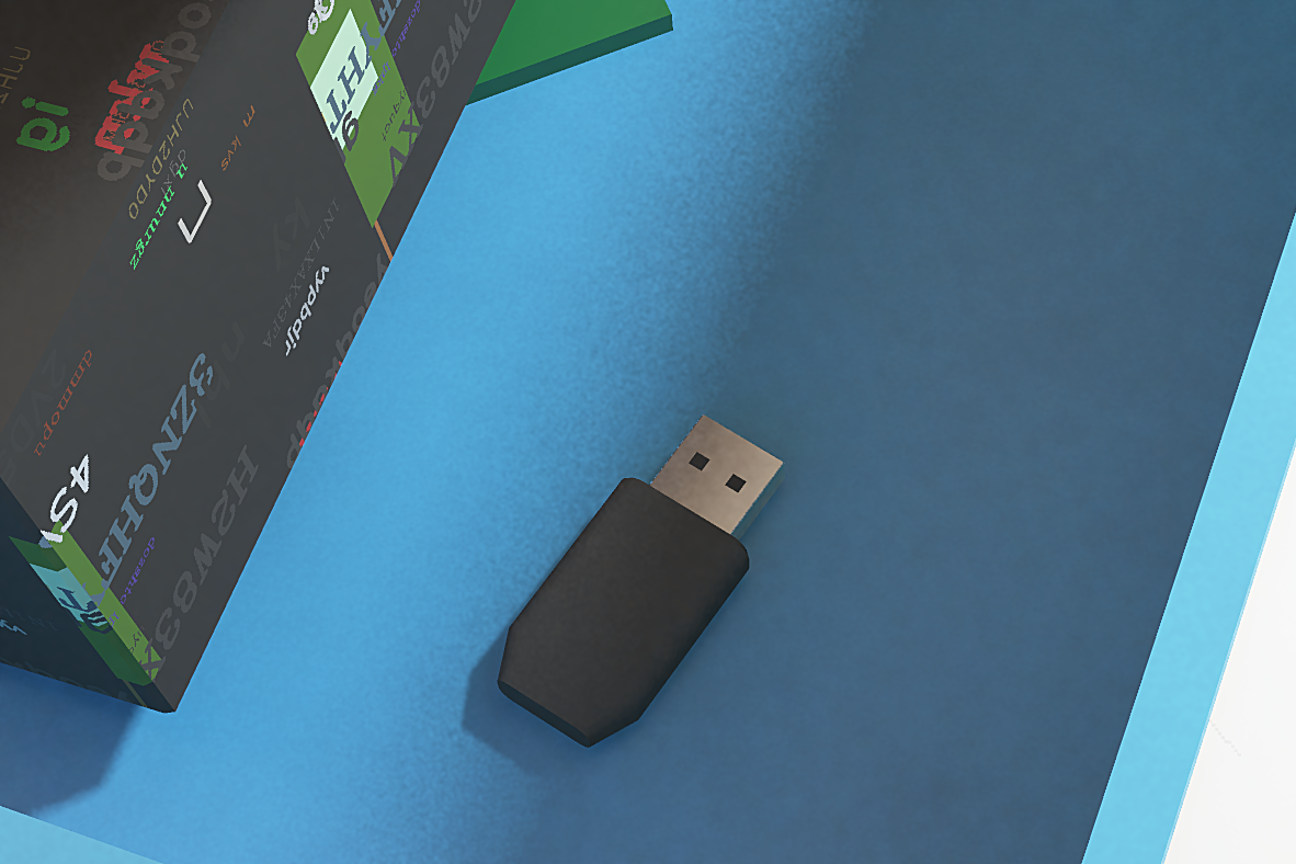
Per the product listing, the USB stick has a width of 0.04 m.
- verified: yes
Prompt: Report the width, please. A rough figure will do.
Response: 0.04 m, going by the figure you gave.

